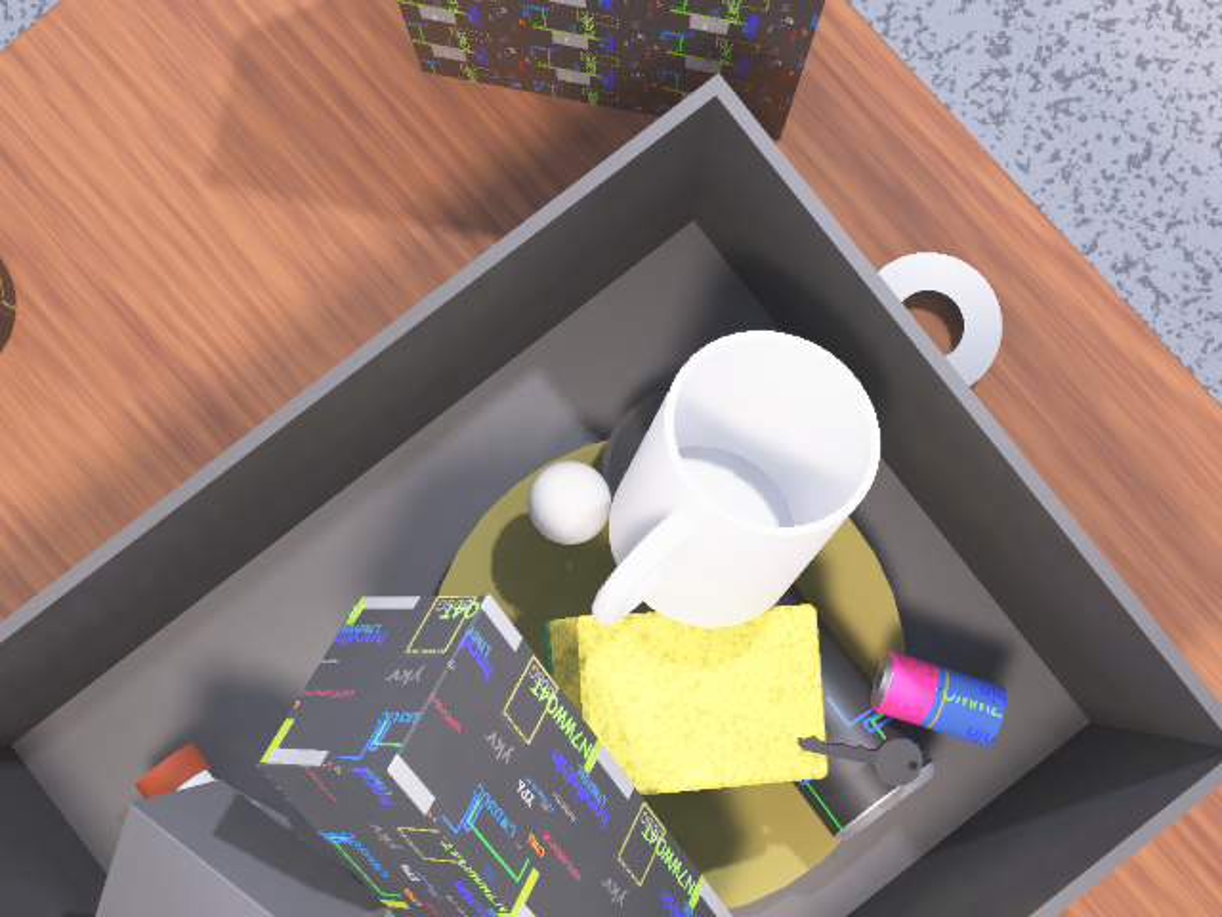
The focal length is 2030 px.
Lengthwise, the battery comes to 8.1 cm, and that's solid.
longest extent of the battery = 8.1 cm
